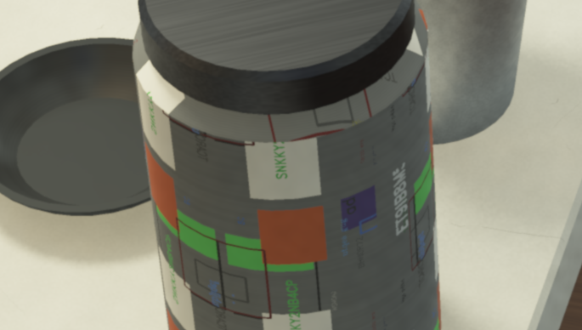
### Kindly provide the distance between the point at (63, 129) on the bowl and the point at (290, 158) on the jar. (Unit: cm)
It comes to 18.3 cm.

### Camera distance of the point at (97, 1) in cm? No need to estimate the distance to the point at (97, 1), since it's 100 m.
That 100 m doesn't fit this picture. I'd estimate 104.5 cm.

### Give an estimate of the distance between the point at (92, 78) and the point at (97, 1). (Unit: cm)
I'd say 4.7 cm.

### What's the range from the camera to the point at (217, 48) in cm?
I'd estimate 81.9 cm.

